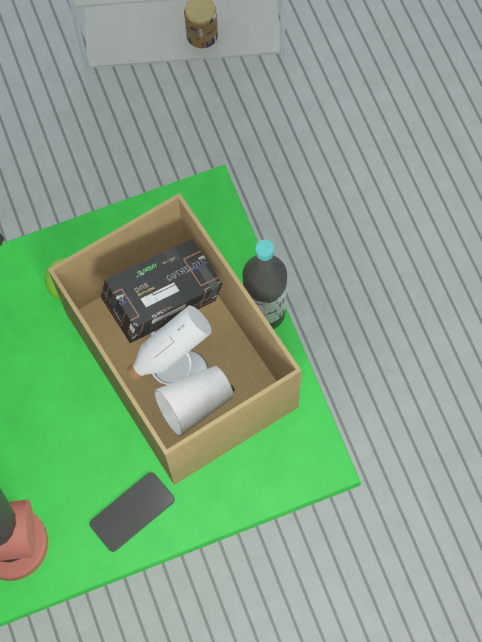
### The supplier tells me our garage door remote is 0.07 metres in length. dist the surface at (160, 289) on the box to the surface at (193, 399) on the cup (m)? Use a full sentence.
The Euclidean distance from the surface at (160, 289) on the box to the surface at (193, 399) on the cup measures 0.2 m.

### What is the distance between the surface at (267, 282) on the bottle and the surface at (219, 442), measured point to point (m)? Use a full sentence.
Measured in 3D, the distance from the surface at (267, 282) on the bottle to the surface at (219, 442) is 0.28 m.

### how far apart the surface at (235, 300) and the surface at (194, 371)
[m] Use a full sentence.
Going straight from the surface at (235, 300) to the surface at (194, 371) covers 0.15 m.

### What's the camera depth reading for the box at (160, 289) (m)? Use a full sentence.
Measured from the camera, the box at (160, 289) is 2.22 m away.

